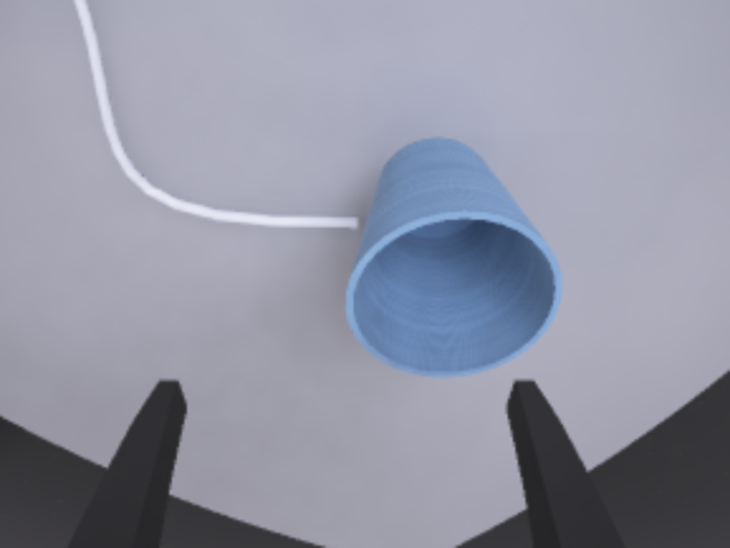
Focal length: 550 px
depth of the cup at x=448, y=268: 28 cm
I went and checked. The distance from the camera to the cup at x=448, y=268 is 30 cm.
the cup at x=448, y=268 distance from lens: 30 cm
